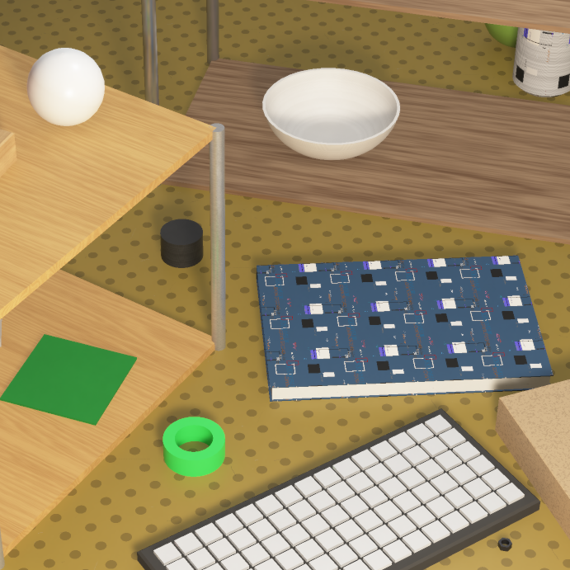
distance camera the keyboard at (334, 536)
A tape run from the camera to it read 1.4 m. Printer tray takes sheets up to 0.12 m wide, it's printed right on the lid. 1.4 m.
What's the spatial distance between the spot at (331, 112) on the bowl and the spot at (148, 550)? 0.6 m.
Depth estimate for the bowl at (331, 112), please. 1.9 m.
